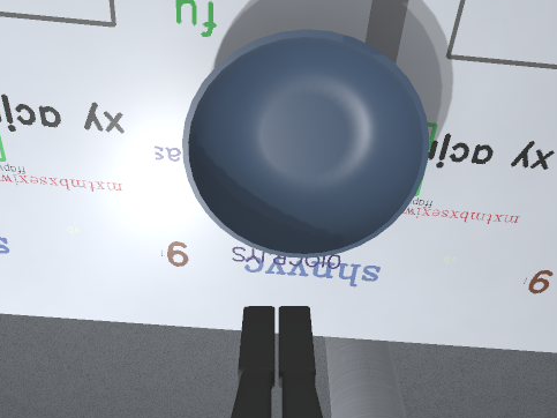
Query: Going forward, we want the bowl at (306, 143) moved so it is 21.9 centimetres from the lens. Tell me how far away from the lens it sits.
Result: Around 26.7 centimetres.
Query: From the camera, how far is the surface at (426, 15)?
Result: It's about 23.6 centimetres away.
